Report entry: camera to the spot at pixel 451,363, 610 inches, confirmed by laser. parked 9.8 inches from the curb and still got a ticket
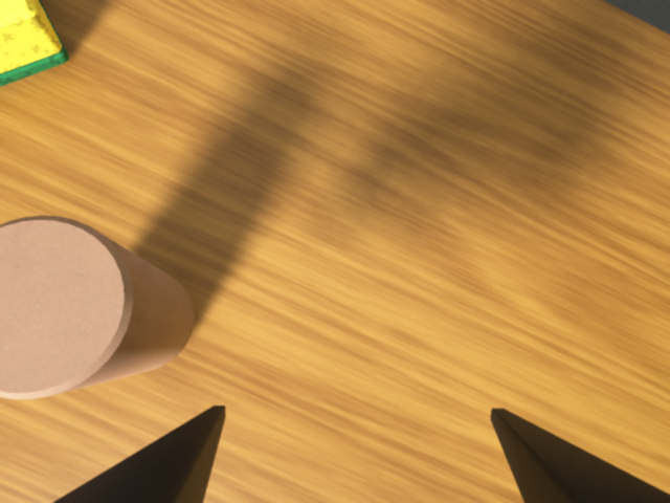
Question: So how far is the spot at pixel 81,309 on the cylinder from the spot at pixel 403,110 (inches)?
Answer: 6.6 inches

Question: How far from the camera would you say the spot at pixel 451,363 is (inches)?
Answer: That 610 inches doesn't fit this picture. I'd estimate 7.5 inches.

